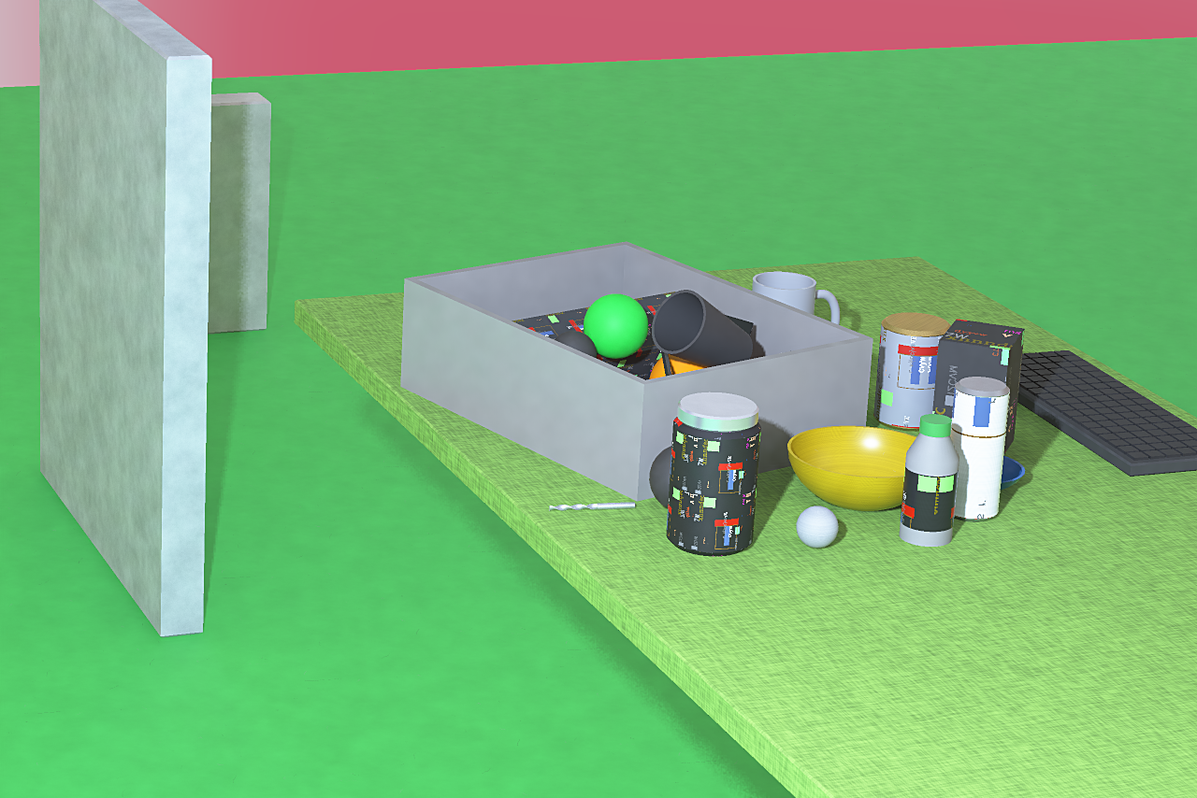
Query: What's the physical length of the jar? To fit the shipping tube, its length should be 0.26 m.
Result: 0.15 m
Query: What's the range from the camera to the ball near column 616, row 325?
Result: 3.3 m
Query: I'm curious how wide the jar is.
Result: 0.08 m
